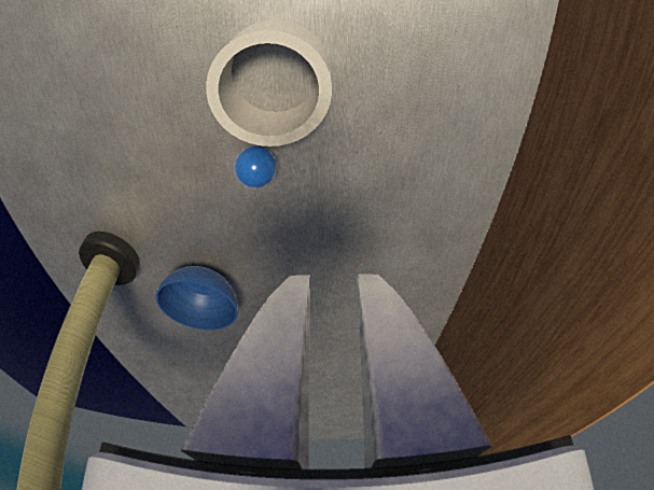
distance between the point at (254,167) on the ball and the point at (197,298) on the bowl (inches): 10.3
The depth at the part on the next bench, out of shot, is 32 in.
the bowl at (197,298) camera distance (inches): 19.2
